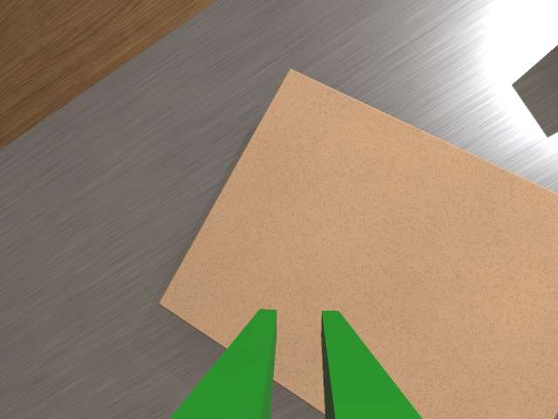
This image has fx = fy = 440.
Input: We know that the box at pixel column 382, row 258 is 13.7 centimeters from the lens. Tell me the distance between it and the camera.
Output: 13.7 centimeters.
